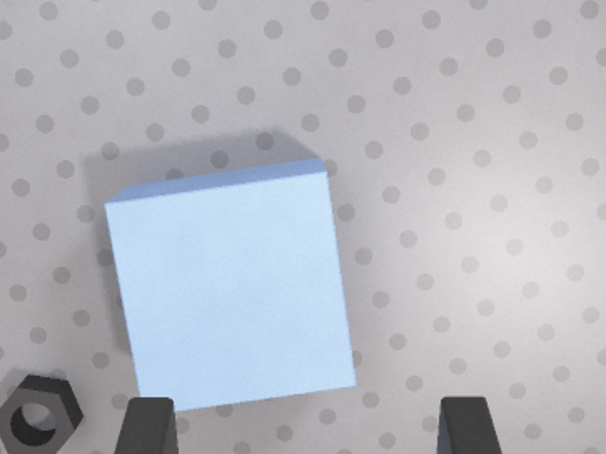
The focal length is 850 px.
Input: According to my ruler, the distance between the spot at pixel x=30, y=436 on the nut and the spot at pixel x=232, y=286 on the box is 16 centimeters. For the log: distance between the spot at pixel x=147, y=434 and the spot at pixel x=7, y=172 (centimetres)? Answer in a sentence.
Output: I get 37.8cm.
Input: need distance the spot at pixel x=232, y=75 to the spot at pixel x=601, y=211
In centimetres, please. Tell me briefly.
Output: 21cm
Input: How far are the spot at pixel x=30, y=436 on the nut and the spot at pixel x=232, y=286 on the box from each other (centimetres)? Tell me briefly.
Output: According to the information above, 16cm.
